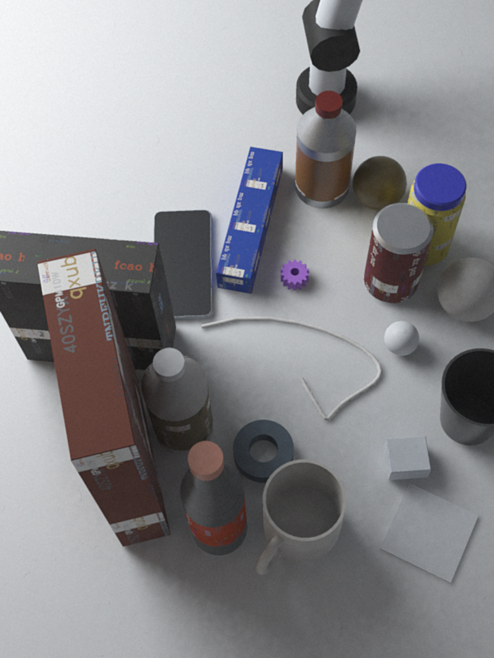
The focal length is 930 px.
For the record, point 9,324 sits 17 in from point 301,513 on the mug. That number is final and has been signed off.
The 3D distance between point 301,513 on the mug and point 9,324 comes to 17 in.
